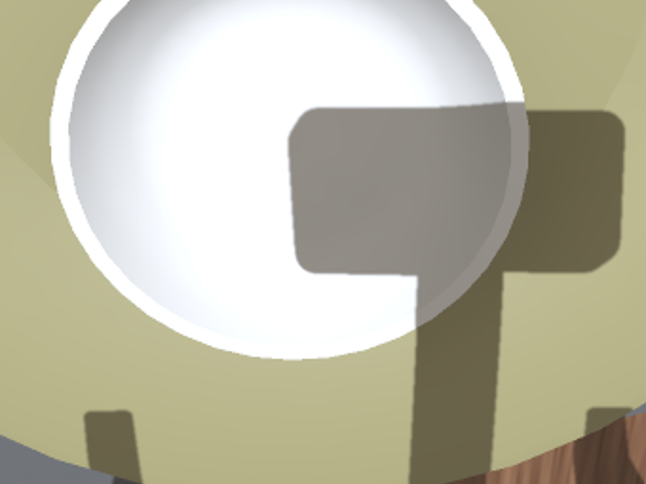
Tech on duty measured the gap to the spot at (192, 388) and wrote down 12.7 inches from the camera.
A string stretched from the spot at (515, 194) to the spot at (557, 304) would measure 1.8 inches.
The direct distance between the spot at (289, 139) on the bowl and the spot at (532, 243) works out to 2.7 inches.
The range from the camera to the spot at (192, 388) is 12.7 inches.
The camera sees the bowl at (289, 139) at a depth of 11.4 inches.
